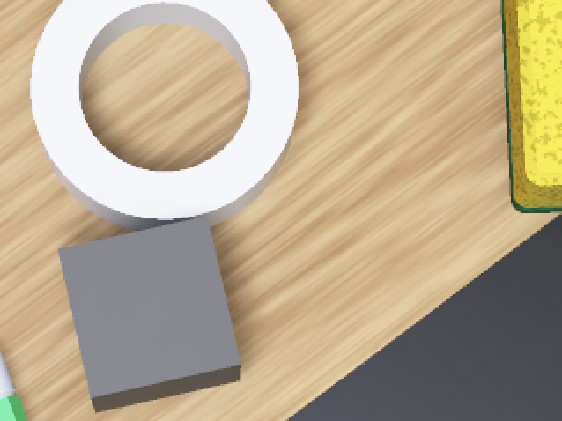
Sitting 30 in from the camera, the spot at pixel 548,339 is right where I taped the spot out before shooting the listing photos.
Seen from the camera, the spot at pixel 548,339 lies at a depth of 30 in.
